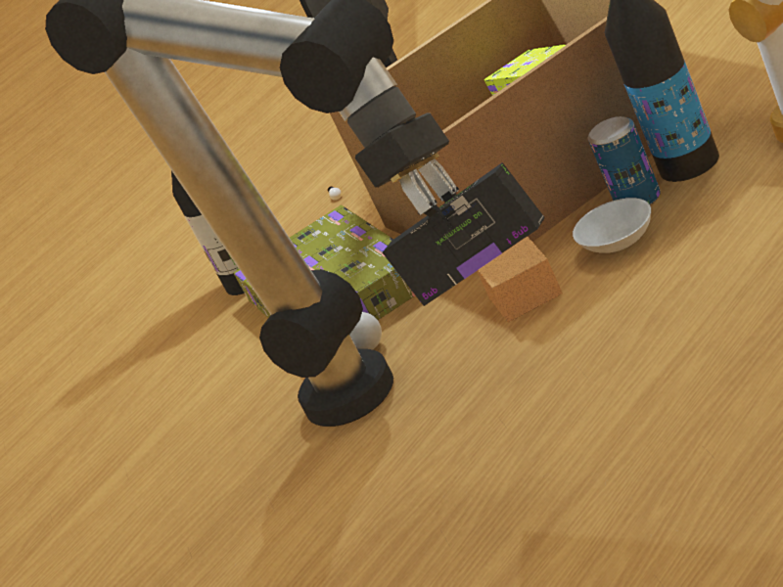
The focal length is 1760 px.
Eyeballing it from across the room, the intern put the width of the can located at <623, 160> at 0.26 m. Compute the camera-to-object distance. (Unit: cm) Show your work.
Real size ≈ 6.4 cm
Edges: (602, 173), (646, 155)
Size in pixels = √((646 − 602)² + (173 − 155)²) = 48 px
Distance from the camera = focal length × real size / size in pixels = 1760 × 6.4 / 48 = 234.7 cm
